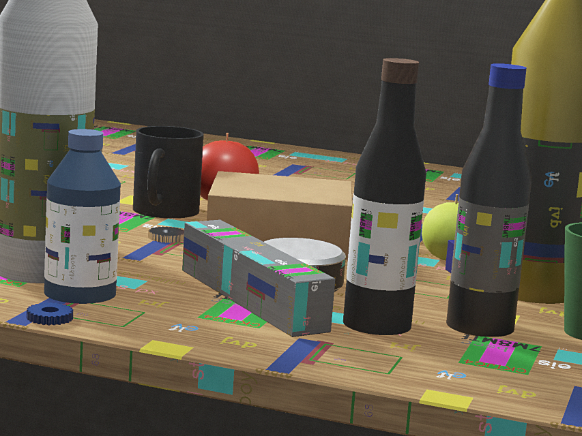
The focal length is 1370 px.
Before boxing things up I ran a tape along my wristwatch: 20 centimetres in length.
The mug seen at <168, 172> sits 149.6 centimetres from the camera.
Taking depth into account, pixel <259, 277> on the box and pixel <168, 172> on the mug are 34.4 centimetres apart.
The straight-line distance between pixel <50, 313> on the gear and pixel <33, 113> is 18.6 centimetres.
